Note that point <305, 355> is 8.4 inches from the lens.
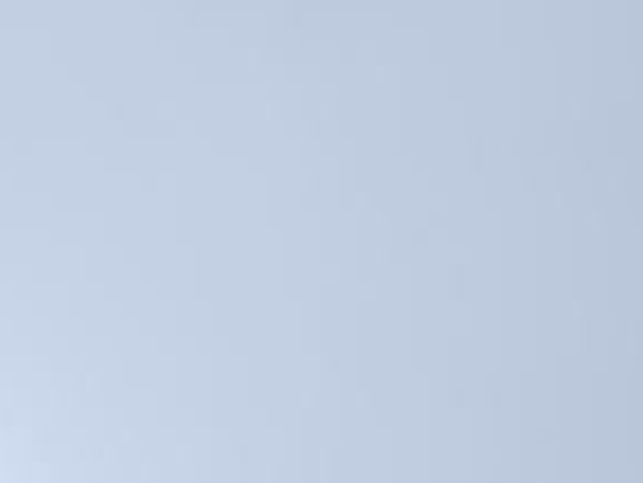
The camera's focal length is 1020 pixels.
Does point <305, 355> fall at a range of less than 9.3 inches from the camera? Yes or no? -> Yes.
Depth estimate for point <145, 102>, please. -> Roughly 8.1 inches.
